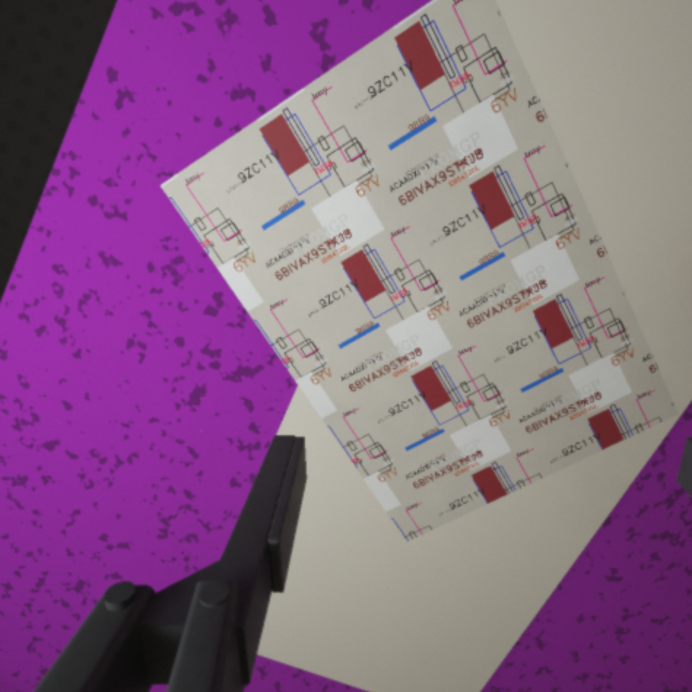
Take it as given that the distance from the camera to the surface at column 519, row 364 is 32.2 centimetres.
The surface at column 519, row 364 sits 32.2 centimetres from the camera.
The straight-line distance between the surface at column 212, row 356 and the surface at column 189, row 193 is 9.9 centimetres.
